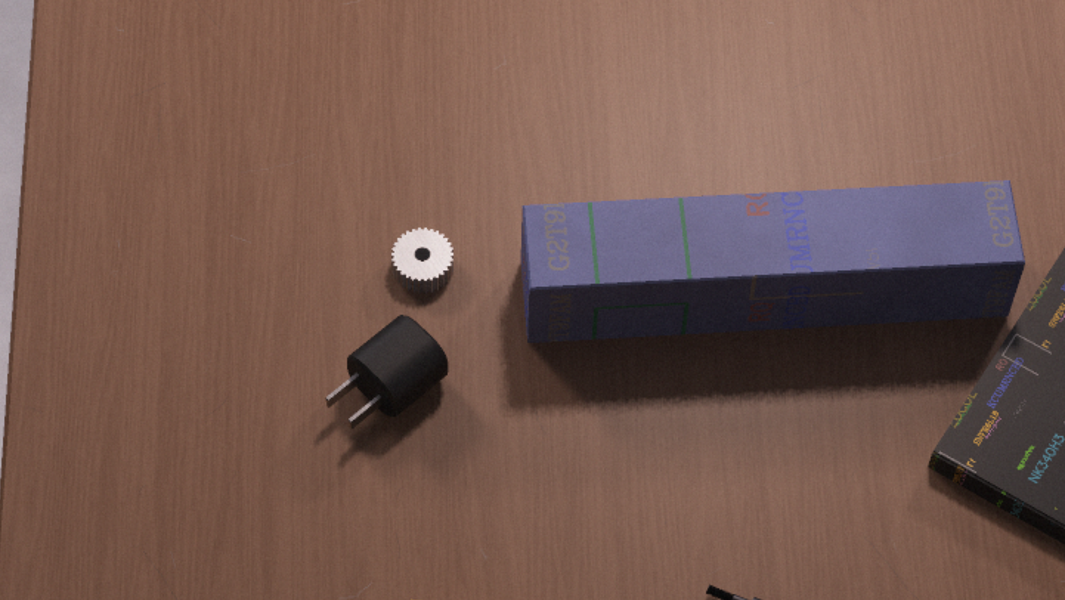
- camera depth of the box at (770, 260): 108.5 cm
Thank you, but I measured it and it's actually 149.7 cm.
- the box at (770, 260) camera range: 149.7 cm
